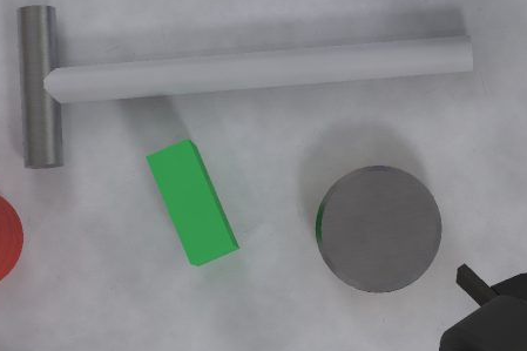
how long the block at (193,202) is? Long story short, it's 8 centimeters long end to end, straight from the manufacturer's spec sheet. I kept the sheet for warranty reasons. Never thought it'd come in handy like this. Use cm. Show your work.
True span = 8.0 cm (as stated)
Answer: 8.0 cm
